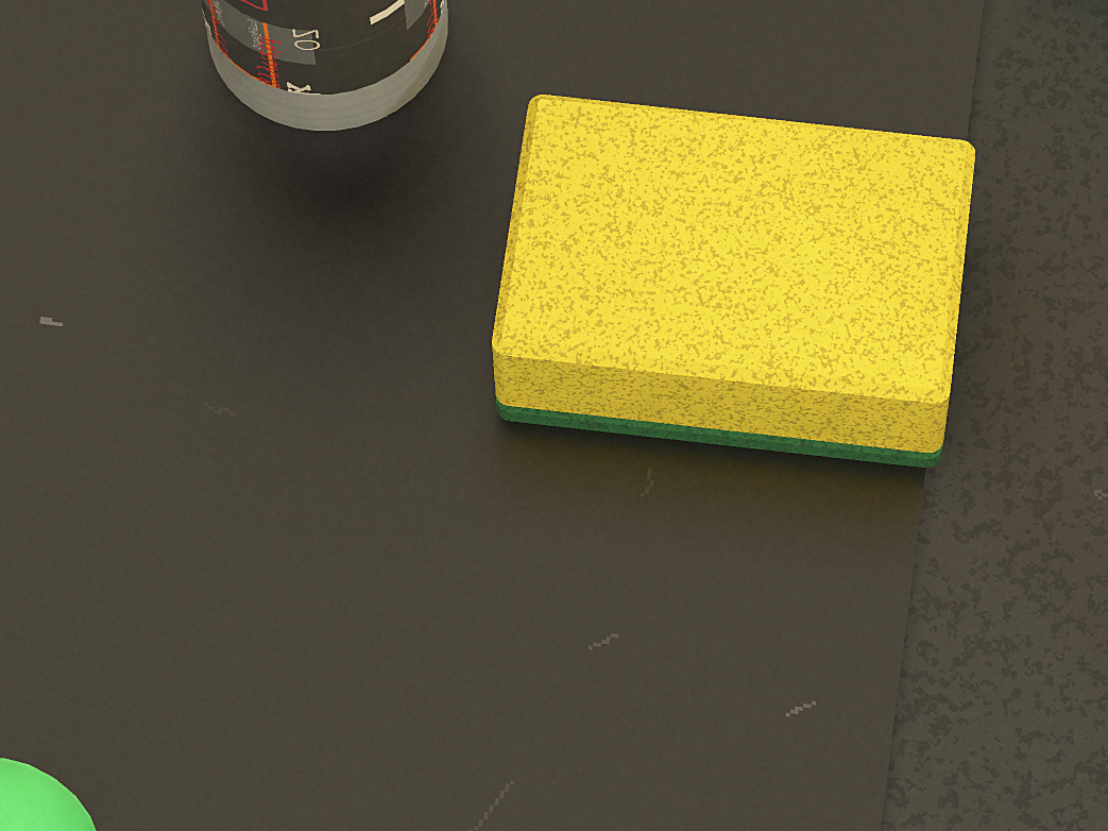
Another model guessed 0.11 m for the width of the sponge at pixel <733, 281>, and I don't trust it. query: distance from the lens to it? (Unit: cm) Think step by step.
True size ≈ 8.6 cm
Opposite edges: (504, 255), (958, 305)
Size in pixels = √((958 − 504)² + (305 − 255)²) = 457 px
Focal length ≈ 4570 px
Distance from the camera = focal length × true size ÷ size in pixels = 4570 × 8.6 ÷ 457 = 86.0 cm
